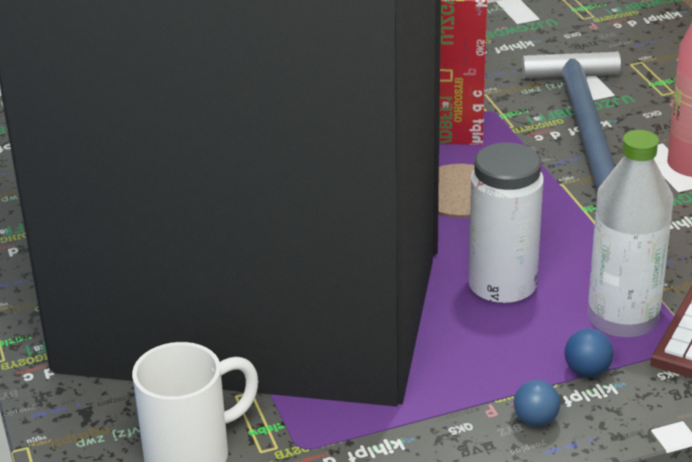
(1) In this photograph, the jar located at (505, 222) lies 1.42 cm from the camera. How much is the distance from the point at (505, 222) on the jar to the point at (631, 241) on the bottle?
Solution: 0.12 metres
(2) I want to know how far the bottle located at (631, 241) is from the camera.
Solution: 1.37 metres
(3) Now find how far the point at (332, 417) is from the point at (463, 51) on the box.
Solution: 0.47 metres
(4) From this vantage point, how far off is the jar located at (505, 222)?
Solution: Roughly 1.42 metres. The 1.42 cm figure must have the wrong number or unit.
